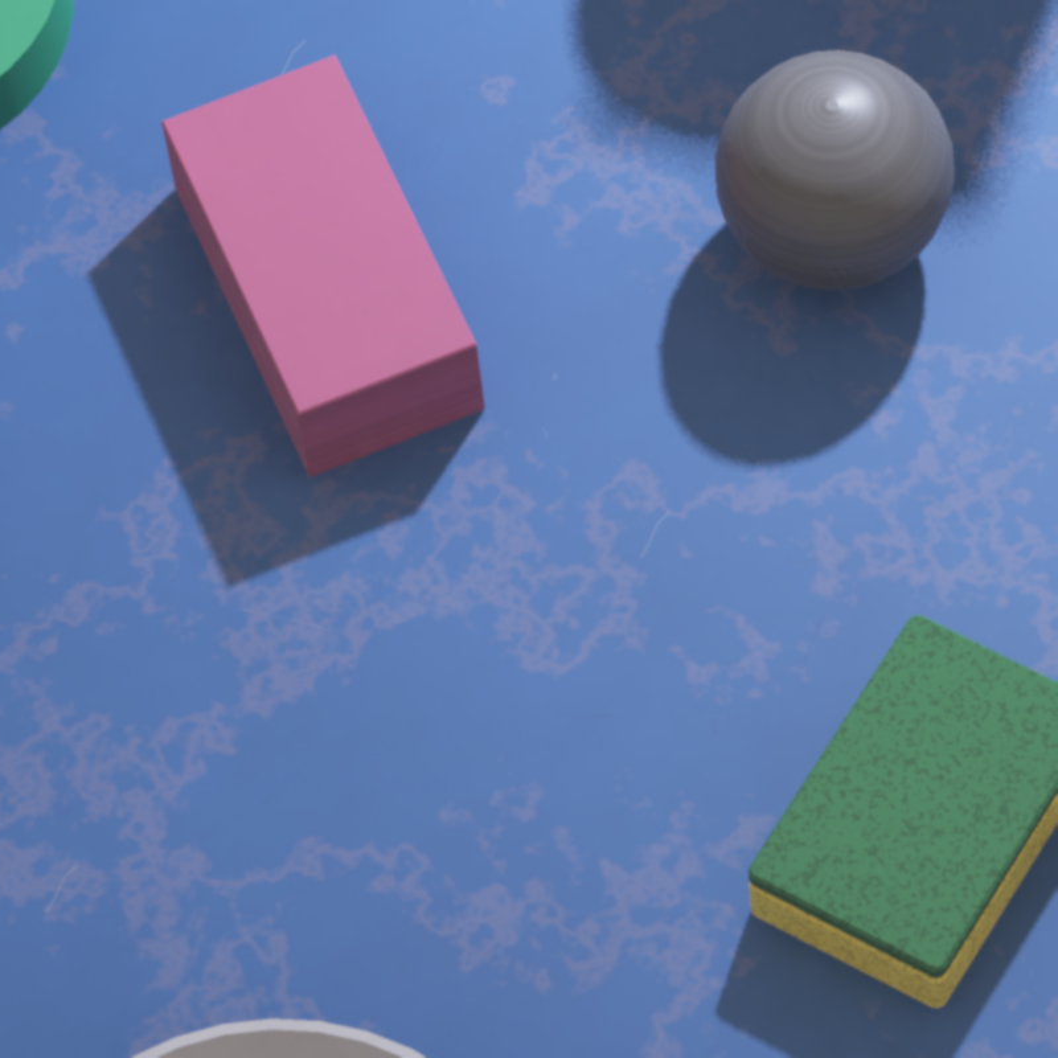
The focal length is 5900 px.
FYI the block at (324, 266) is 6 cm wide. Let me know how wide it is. 6 cm
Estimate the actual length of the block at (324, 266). 12 cm
